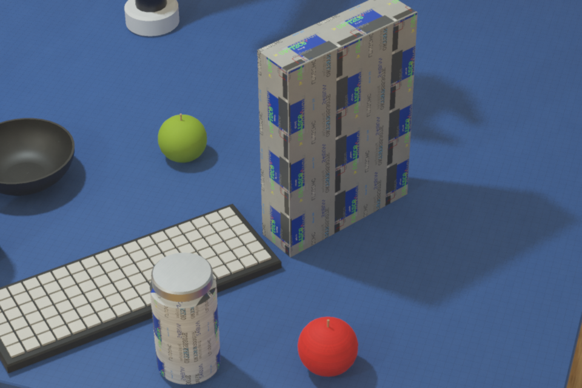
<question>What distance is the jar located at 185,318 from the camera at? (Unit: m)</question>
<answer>The jar located at 185,318 sits about 1.5 metres away.</answer>
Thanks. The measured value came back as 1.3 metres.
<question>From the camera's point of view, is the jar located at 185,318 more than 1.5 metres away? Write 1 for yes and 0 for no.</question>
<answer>0</answer>
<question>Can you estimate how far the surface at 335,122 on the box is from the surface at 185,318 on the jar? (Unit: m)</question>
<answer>Straight line: 0.3 metres.</answer>
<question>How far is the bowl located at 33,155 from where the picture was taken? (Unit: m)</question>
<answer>That's 1.6 metres.</answer>
